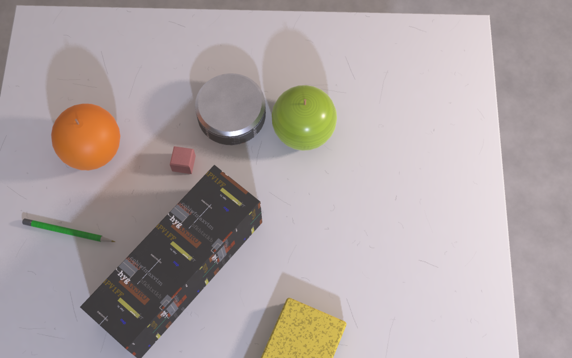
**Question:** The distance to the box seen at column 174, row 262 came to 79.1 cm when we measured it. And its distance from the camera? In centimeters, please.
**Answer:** 79.1 cm

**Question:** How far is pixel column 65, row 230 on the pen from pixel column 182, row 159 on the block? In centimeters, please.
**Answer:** About 15.7 cm

